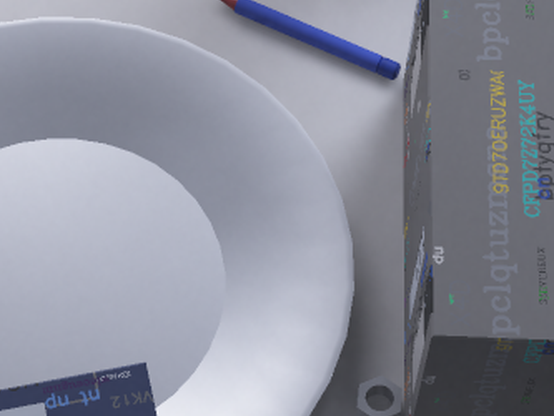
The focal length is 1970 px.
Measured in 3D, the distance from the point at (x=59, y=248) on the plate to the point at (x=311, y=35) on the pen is 14 cm.
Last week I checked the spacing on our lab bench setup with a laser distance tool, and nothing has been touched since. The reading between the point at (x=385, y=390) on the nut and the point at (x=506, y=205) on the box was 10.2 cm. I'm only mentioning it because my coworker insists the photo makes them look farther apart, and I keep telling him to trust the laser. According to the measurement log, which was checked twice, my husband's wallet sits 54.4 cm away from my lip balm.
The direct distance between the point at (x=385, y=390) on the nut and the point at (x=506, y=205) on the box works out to 10.2 cm.
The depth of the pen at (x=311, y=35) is 81.3 cm.
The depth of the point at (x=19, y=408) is 51.9 cm.
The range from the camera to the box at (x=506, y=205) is 67.1 cm.
